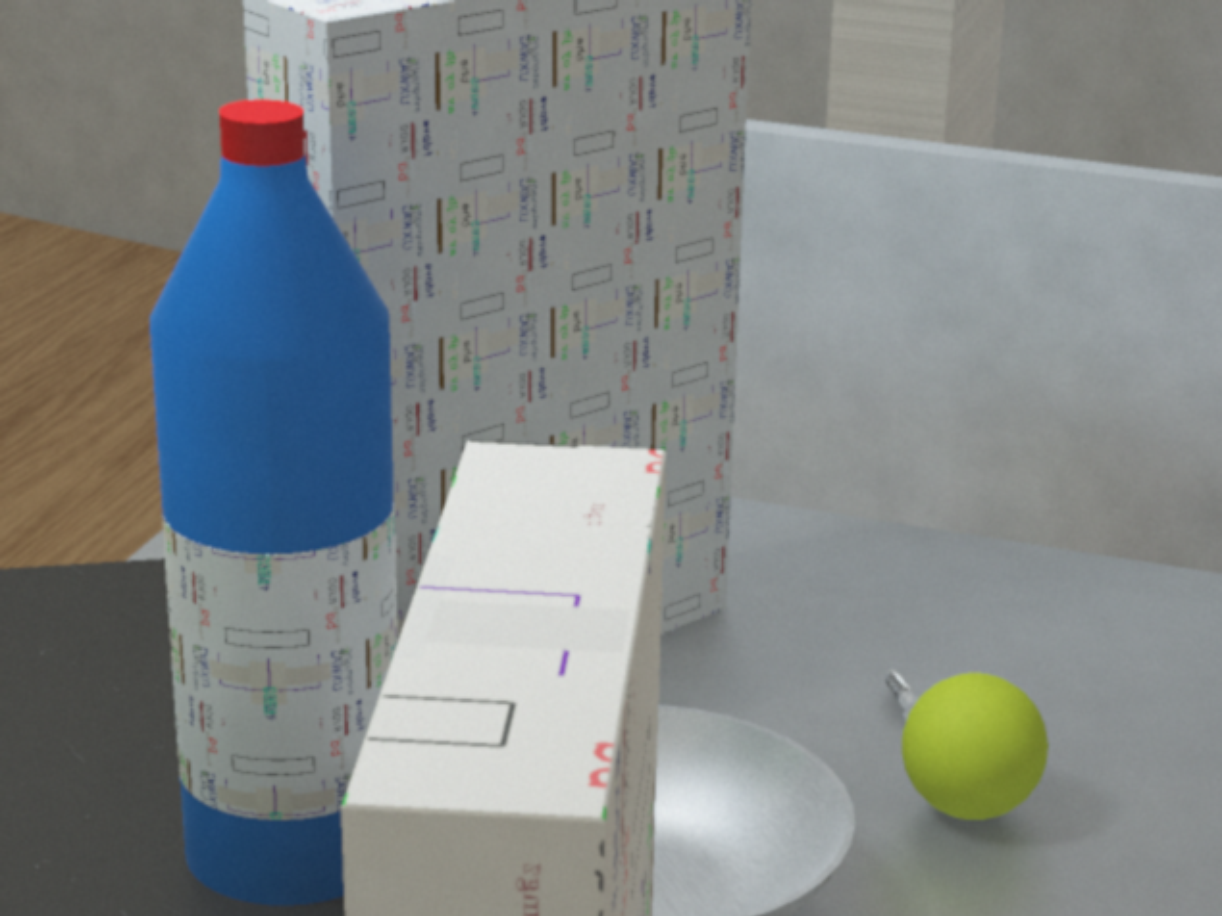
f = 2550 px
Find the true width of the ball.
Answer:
6.1 cm
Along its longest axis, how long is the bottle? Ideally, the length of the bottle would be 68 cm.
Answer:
31.6 cm
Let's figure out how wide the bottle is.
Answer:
8.6 cm
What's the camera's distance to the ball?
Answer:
106.1 cm
